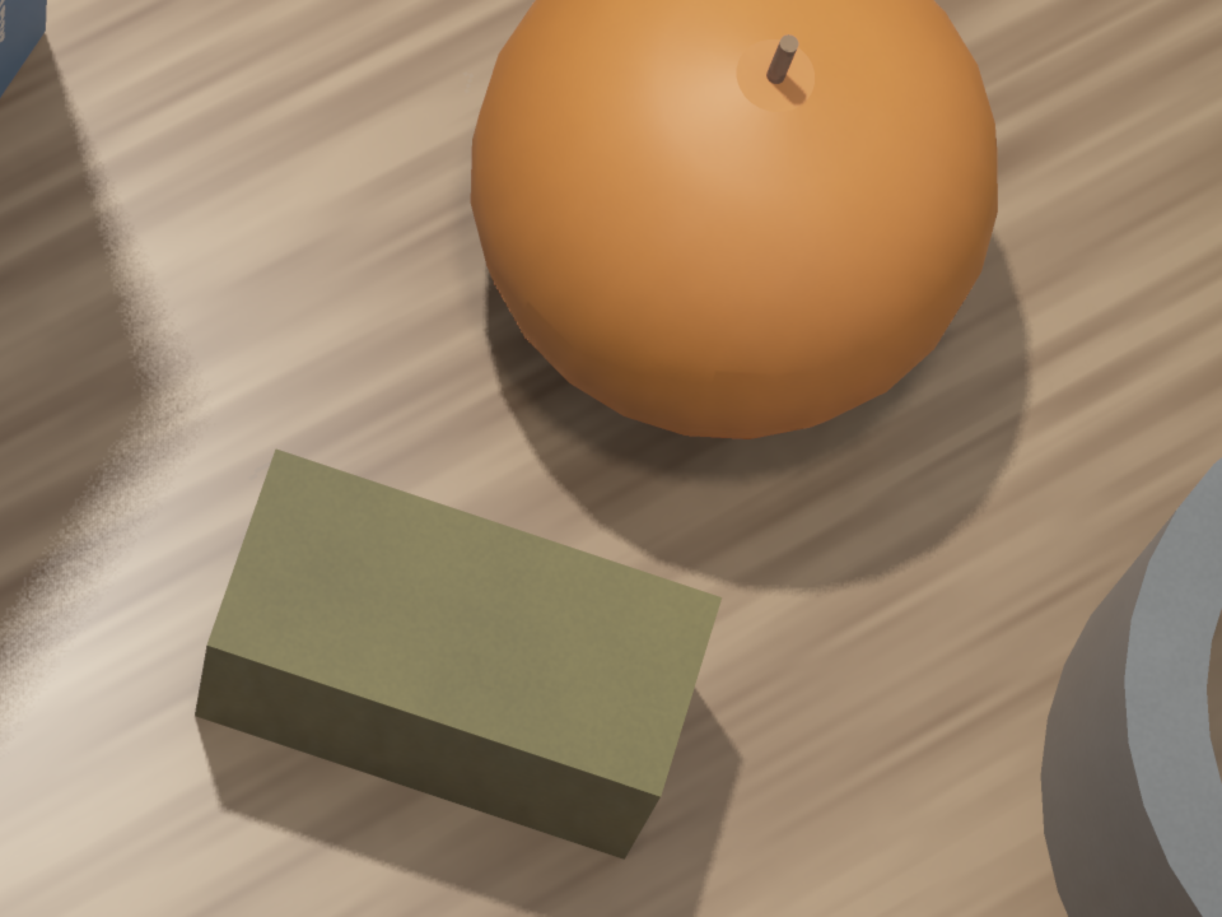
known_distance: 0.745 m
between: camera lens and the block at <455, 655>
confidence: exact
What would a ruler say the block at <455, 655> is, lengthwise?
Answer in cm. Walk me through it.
Depth = 74.5 cm, as given
Endpoints: (229, 580), (680, 730)
Apparent size = √((680 − 229)² + (730 − 580)²) = 475 px
Focal length ≈ 4360 px
Actual size = depth × apparent size / focal length = 74.5 × 475 / 4360 = 8.1 cm
